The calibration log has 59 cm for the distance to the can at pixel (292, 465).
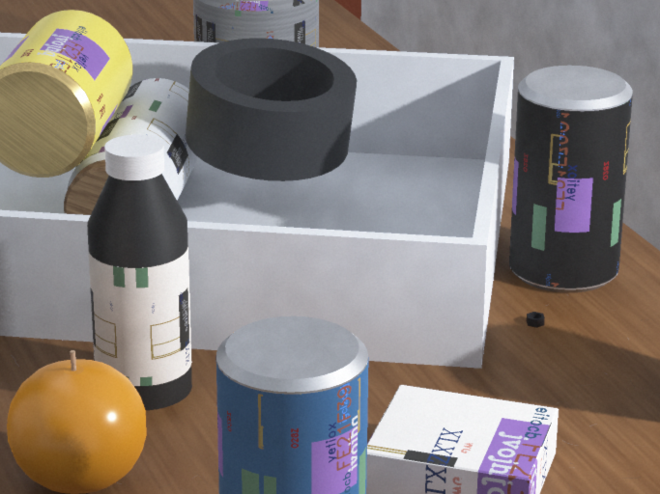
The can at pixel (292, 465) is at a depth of 59 cm.
